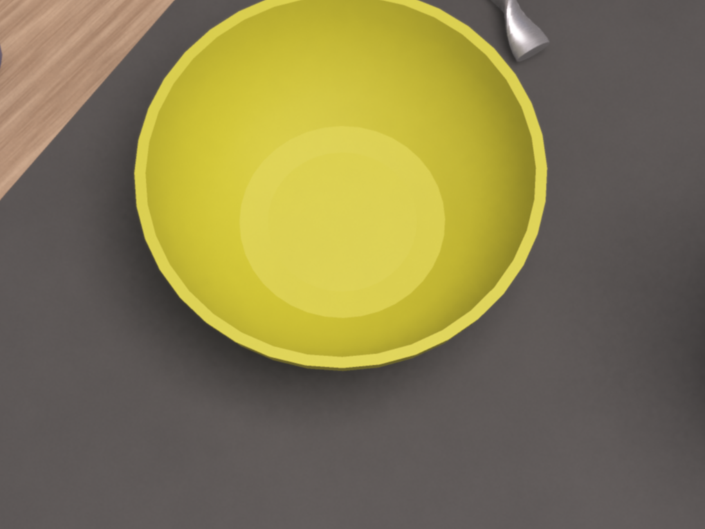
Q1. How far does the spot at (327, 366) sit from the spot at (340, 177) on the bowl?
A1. 79 millimetres

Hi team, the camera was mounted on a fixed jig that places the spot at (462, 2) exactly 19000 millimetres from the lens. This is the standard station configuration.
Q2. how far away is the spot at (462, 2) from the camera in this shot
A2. About 625 millimetres, going by the photo. Is 19000 millimetres a typo?

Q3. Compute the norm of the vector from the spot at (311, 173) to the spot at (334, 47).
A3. 37 millimetres

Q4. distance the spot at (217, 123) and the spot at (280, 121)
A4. 21 millimetres

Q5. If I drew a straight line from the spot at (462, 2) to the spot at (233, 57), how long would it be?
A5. 81 millimetres

